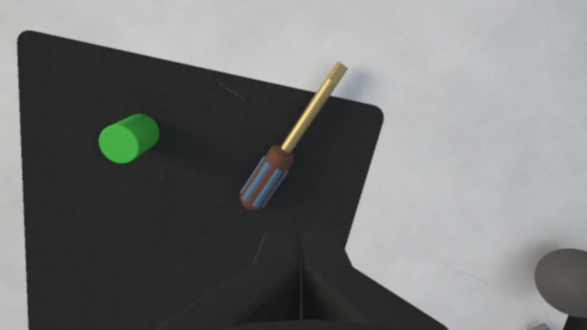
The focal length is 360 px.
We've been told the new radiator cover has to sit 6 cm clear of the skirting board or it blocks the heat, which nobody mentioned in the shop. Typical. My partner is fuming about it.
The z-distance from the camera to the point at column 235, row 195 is 22 cm.
